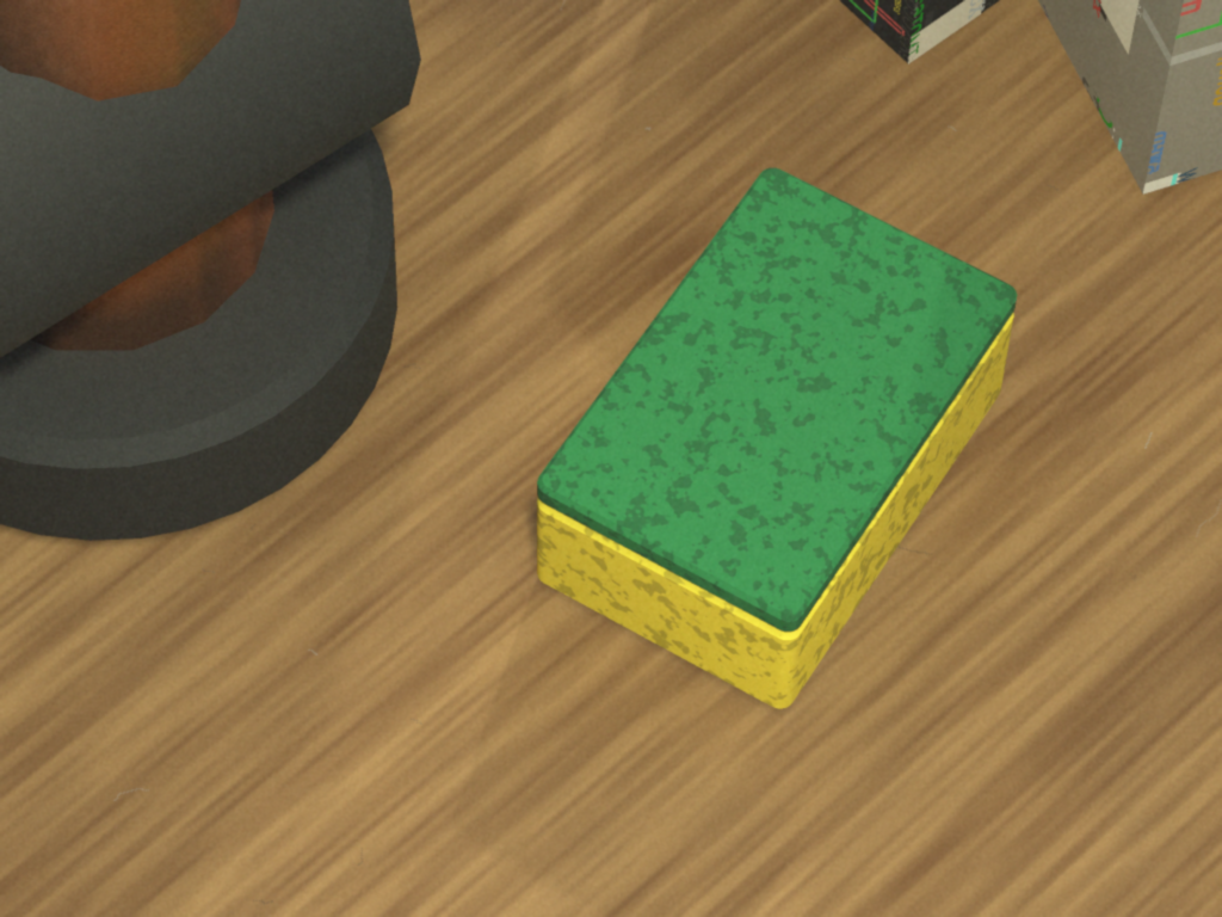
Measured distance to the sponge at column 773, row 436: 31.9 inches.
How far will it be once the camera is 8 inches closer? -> 23.9 inches
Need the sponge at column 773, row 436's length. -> roughly 3.7 inches
